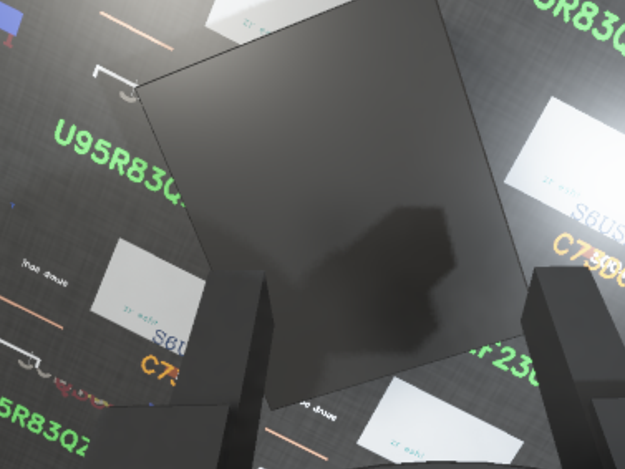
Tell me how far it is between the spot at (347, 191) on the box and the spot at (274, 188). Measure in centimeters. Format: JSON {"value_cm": 2.6}
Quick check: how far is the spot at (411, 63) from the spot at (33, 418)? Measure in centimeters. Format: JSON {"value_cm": 27}
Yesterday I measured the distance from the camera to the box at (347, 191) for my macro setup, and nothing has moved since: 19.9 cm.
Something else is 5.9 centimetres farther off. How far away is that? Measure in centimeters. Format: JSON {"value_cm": 25.8}
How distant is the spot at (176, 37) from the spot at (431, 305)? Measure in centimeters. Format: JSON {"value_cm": 16.6}
